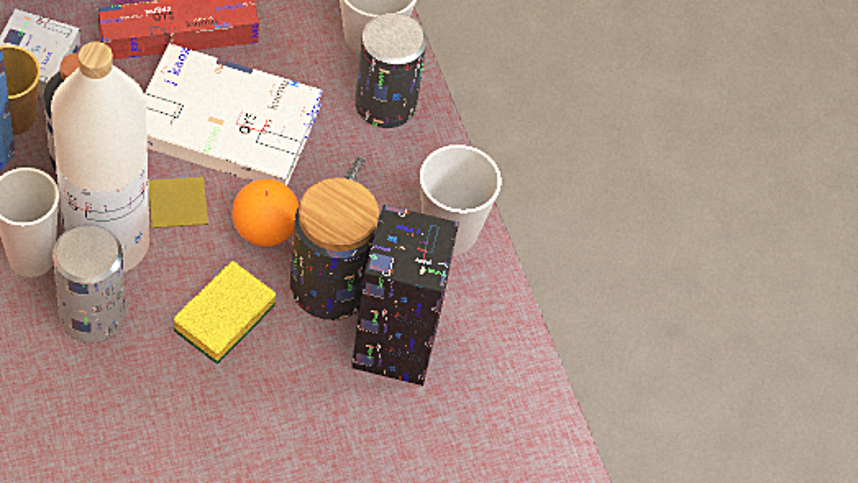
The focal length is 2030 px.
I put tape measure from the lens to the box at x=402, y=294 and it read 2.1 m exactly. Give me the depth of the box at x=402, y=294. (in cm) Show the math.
Distance from the camera ~ 210.0 cm (from the question)
So the depth is 210.0 cm.
